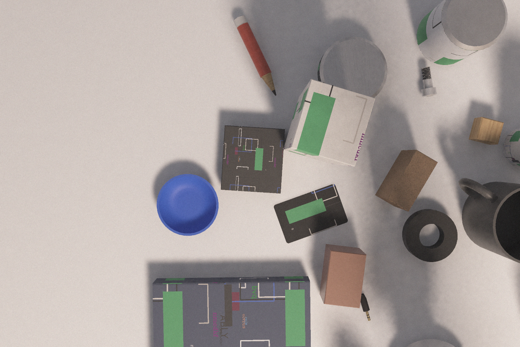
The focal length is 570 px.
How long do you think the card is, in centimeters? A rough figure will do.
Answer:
9
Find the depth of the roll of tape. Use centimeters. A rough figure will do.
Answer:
73
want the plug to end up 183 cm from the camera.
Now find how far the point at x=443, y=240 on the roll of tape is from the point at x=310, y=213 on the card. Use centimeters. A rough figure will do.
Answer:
17
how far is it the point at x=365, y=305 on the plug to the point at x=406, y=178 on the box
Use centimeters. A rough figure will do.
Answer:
18
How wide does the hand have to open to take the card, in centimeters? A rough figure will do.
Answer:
5
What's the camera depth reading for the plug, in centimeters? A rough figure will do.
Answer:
75
